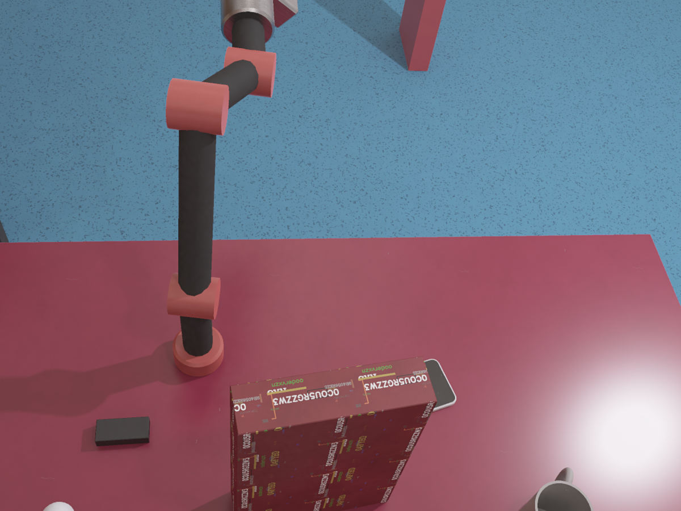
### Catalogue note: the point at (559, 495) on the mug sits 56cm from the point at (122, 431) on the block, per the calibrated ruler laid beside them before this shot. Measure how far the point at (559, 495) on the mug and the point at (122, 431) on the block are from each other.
56cm

